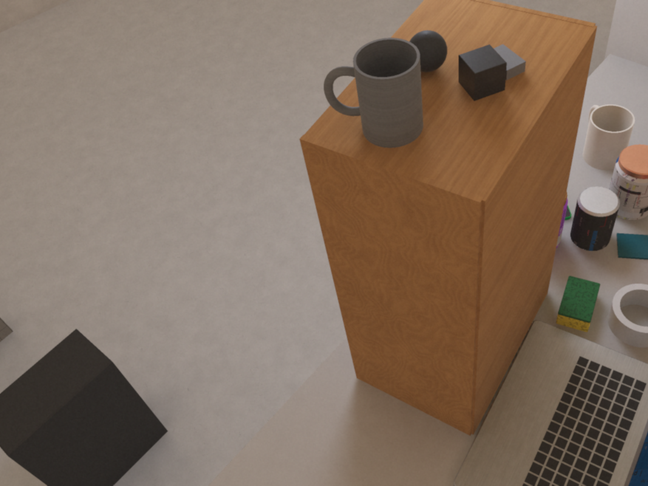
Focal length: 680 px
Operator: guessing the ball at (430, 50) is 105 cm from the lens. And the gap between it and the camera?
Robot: Somewhere near 76.9 cm.
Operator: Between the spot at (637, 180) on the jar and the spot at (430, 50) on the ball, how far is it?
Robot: That's roughly 66.6 cm.
